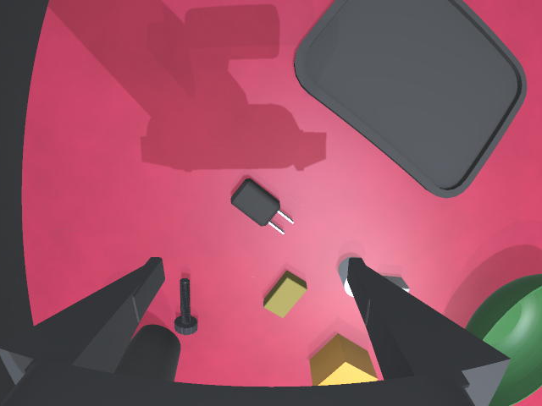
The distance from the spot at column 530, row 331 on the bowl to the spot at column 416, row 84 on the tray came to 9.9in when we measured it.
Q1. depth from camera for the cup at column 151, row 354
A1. about 7.8in

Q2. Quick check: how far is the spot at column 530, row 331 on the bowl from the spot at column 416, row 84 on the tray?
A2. 9.9in

